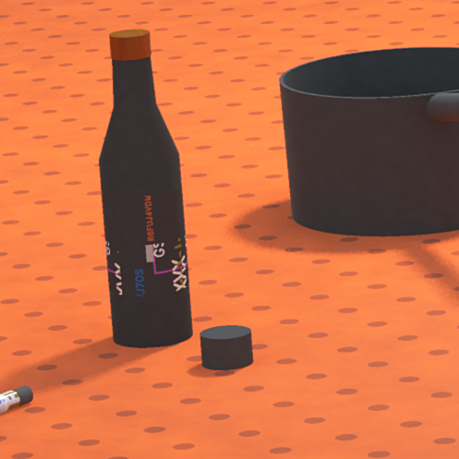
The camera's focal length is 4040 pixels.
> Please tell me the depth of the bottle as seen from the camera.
2.96 m.
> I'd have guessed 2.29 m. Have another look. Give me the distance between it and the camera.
2.96 m.
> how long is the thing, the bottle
0.24 m.
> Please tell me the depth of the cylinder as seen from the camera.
2.91 m.
